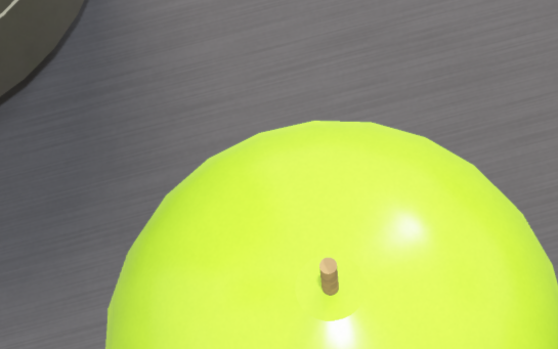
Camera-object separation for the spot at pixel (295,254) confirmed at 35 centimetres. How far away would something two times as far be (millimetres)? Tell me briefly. That would be 700 mm.
